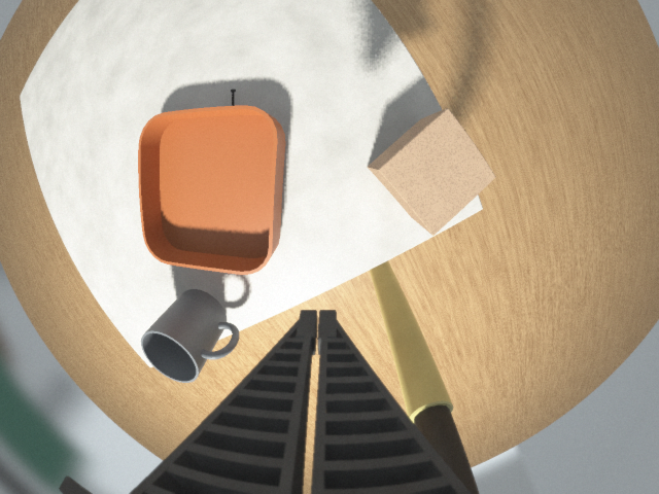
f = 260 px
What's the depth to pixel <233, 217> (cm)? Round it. approx. 29 centimeters
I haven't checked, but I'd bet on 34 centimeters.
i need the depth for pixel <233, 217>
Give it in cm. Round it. approx. 29 centimeters
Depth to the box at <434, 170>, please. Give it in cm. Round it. approx. 20 centimeters
